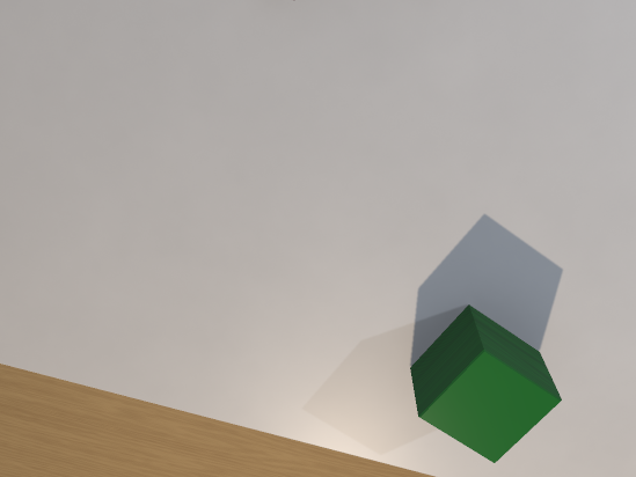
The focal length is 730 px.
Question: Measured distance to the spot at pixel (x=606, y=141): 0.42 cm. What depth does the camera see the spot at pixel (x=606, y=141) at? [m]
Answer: About 0.423 meters, going by the photo. Is 0.42 cm a typo?

